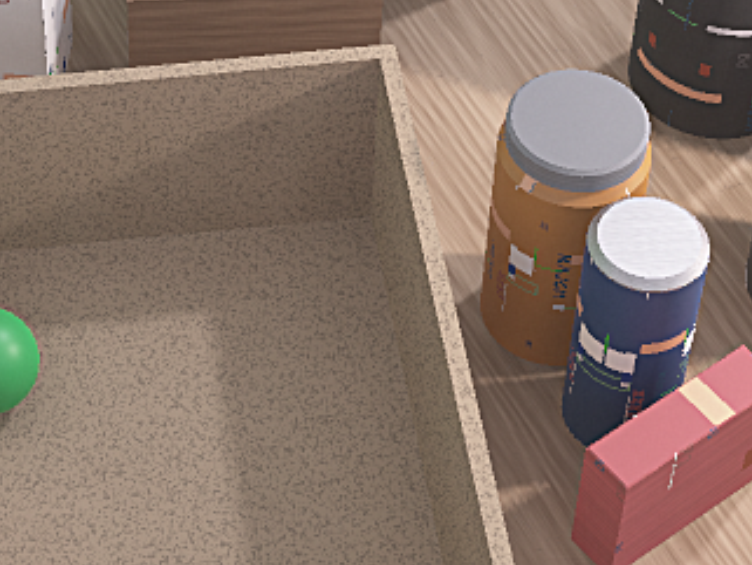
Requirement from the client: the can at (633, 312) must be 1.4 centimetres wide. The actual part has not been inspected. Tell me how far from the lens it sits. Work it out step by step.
True size ≈ 5.2 cm
Endpoints: (574, 315), (693, 333)
Size in pixels = √((693 − 574)² + (333 − 315)²) = 120 px
Focal length ≈ 2660 px
Distance from the camera = focal length × true size / size in pixels = 2660 × 5.2 / 120 = 115.3 cm
